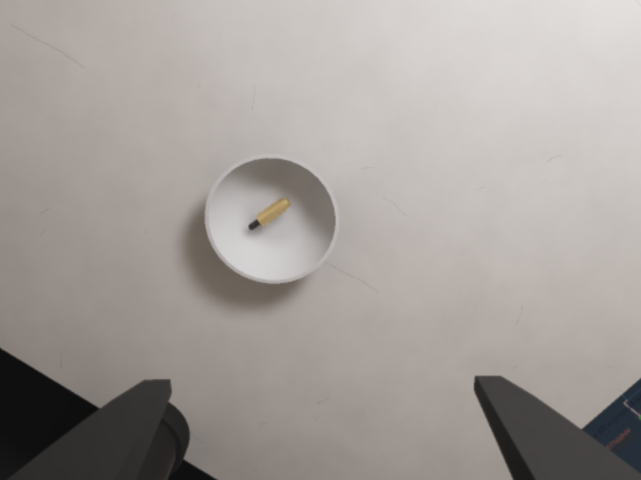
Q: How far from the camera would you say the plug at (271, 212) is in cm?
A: 40cm
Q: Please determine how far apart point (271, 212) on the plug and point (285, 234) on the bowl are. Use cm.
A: 2.7cm
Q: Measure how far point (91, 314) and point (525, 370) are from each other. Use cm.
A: 40.1cm
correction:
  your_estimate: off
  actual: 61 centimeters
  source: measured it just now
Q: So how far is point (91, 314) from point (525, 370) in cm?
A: 61cm
